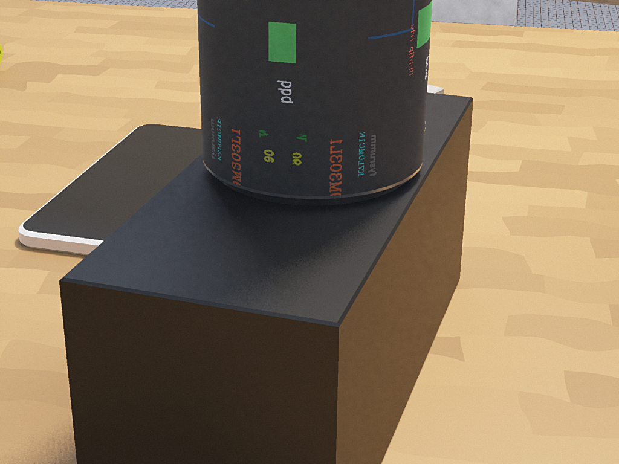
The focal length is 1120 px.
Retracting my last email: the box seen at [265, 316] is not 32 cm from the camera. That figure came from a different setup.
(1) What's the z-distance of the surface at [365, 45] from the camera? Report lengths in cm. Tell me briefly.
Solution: Somewhere near 32.6 cm.
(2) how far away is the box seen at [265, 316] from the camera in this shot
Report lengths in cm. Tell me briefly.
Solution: Somewhere near 28.8 cm.
